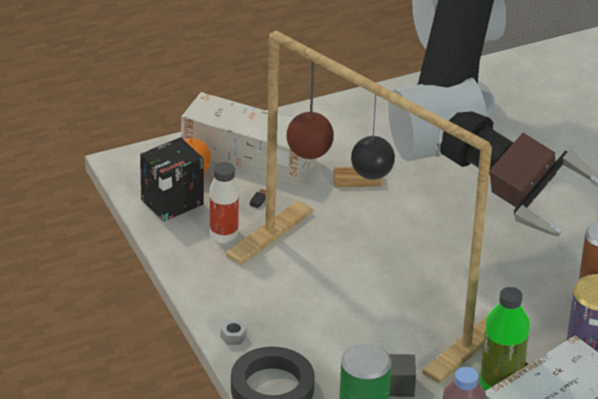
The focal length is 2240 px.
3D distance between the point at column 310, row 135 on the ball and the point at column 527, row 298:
0.41 m
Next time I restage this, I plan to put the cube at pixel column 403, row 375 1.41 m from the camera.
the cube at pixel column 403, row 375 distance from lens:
3.03 m
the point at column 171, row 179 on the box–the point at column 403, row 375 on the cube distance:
0.49 m
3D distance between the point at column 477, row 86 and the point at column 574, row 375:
0.44 m
